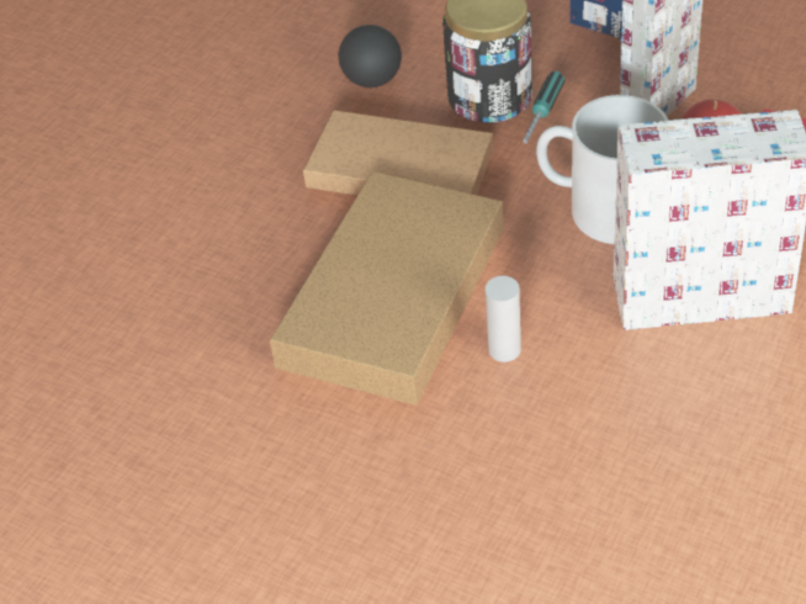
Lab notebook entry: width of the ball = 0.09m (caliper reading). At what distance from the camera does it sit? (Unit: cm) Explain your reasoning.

True size: about 9.0 cm (from the question)
Endpoints: (338, 56), (401, 56)
Size in pixels = 401 - 338 = 63 px
Focal length: about 1490 px
Distance = focal length * true size / size in pixels = 1490 * 9.0 / 63 = 212.9 cm
